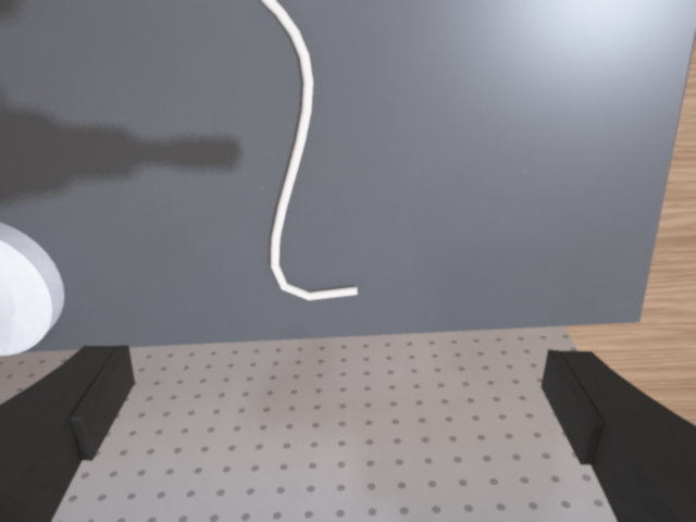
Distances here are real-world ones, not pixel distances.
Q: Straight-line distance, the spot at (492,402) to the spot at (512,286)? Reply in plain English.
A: A string stretched from the spot at (492,402) to the spot at (512,286) would measure 14.2 cm.
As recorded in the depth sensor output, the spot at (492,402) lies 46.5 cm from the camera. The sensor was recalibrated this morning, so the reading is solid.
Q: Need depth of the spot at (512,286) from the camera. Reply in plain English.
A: The spot at (512,286) is at a depth of 36.5 cm.
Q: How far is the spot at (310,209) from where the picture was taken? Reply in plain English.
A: The distance between the lens and the spot at (310,209) is 34.2 cm.
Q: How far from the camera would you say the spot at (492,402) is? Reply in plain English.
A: Along the camera's viewing axis, the spot at (492,402) is 46.5 cm out.
